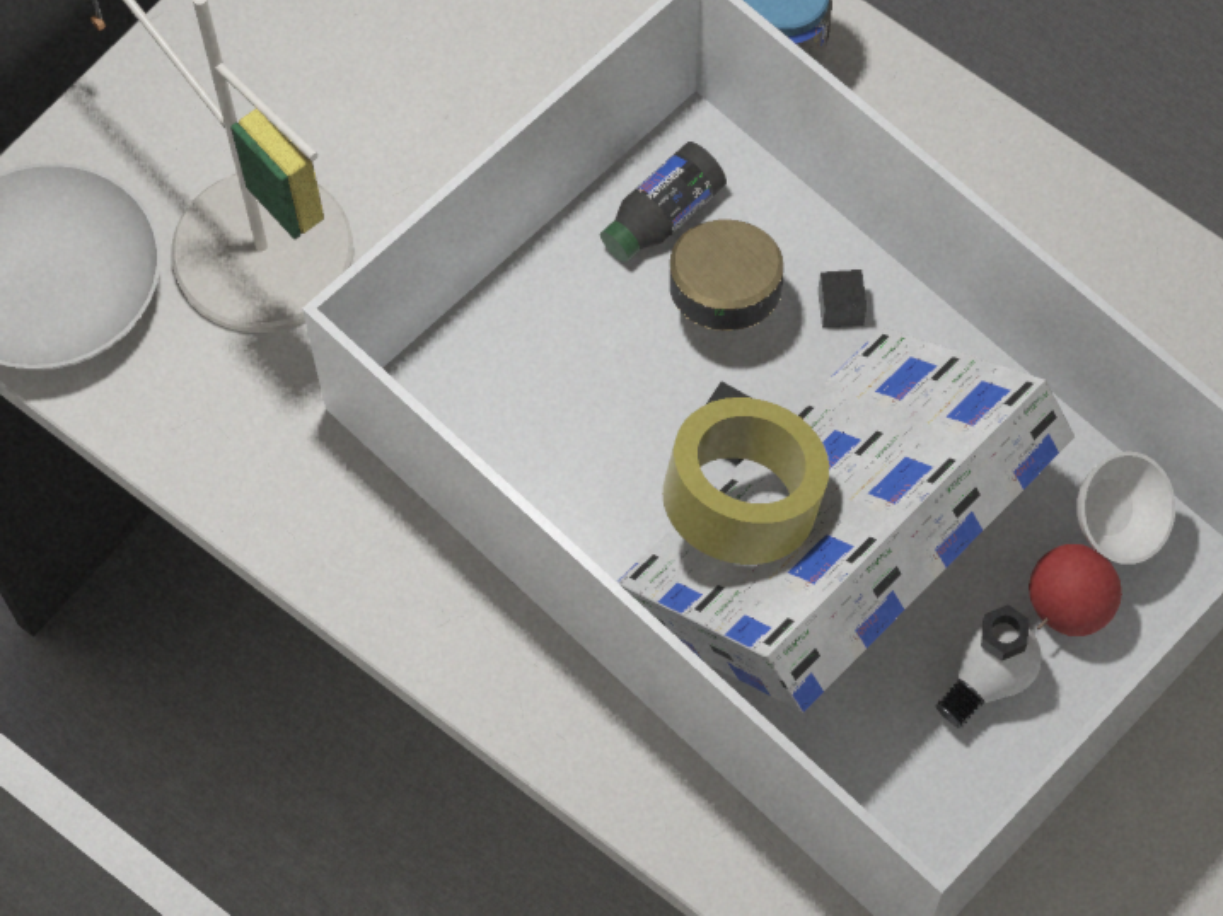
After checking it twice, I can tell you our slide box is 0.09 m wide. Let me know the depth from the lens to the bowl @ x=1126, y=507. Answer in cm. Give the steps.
True size ≈ 7.5 cm
Edges: (1090, 471), (1163, 544)
Size in the image = √((1163 − 1090)² + (544 − 471)²) = 103 px
Focal length ≈ 2870 px
Depth = focal length × true size ÷ size in the image = 2870 × 7.5 ÷ 103 = 209.0 cm
